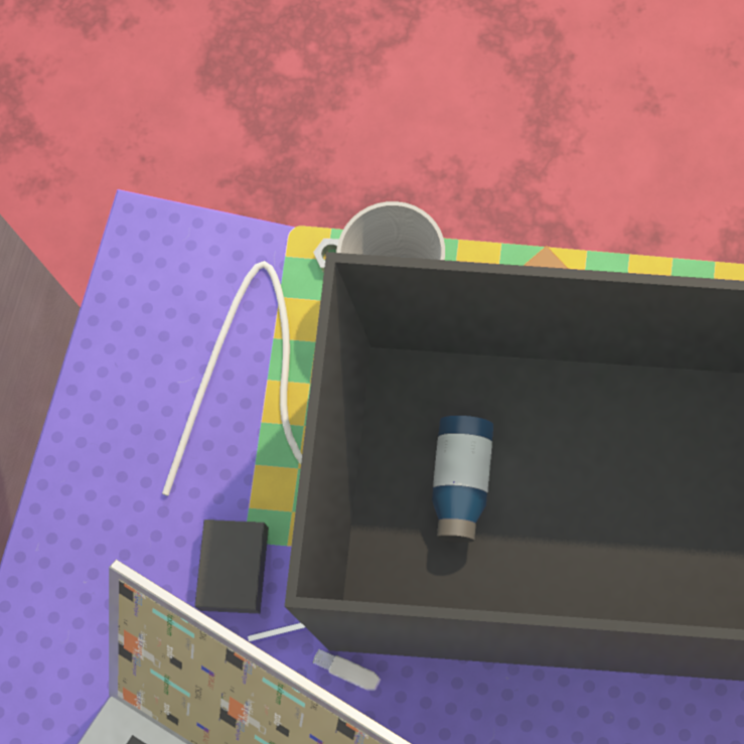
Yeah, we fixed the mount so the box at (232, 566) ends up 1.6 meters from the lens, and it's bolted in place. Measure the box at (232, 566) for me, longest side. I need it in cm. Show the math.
Depth ≈ 160.0 cm (given)
Edges: (227, 611), (236, 521)
Size in pixels = sqrt((236 - 227)^2 + (611 - 521)^2) = 90 px
Focal length ≈ 1990 px
Real size = depth * size in pixels / focal length = 160.0 * 90 / 1990 = 7.2 cm
